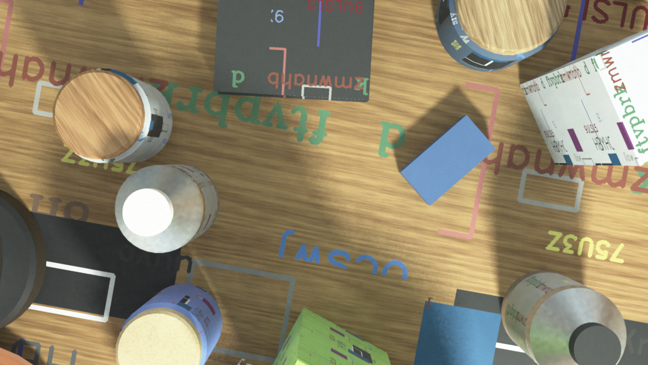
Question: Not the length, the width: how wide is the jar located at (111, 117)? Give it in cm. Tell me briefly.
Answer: The jar located at (111, 117) measures 6.4 cm across.

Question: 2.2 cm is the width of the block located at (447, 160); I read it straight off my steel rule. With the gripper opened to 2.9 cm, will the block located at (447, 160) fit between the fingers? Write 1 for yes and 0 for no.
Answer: 1

